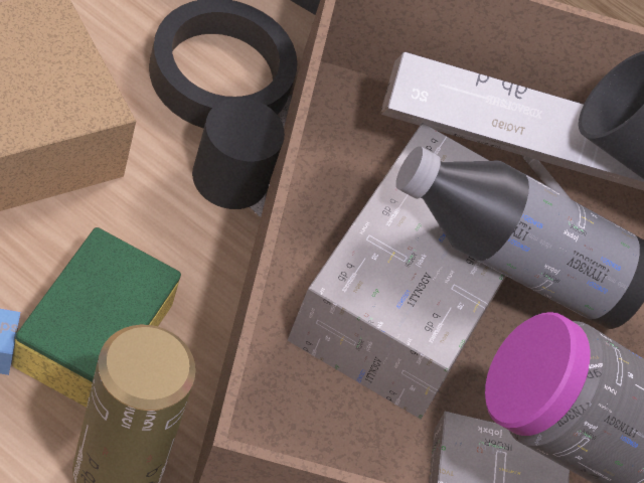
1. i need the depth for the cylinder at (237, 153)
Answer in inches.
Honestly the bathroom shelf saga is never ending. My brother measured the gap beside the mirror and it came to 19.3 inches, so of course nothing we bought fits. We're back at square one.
45.5
